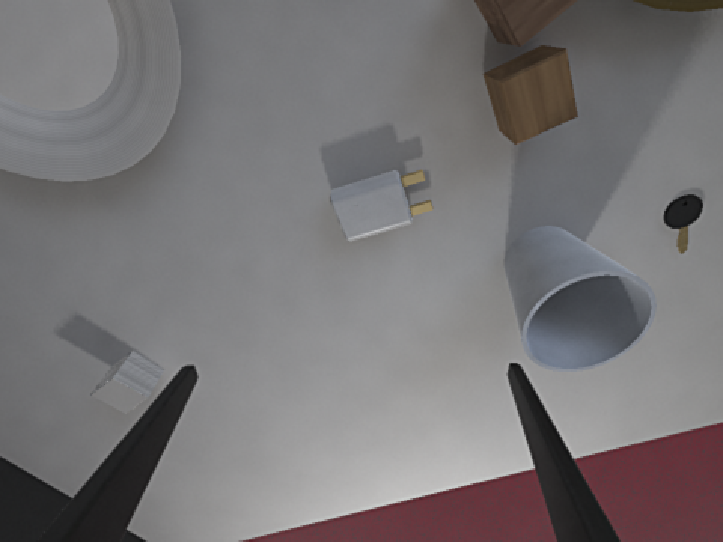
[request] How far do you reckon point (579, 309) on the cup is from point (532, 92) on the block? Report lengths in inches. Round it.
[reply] 6 inches
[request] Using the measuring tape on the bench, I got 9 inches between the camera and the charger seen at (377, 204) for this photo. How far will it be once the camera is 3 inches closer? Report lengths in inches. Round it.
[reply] 6 inches
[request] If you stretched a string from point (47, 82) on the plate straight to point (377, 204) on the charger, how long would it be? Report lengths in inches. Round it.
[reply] 7 inches
